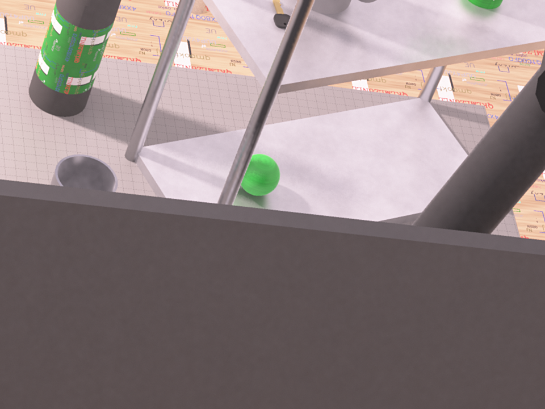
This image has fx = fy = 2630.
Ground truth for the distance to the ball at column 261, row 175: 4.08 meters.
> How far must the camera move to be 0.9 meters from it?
3.18 meters
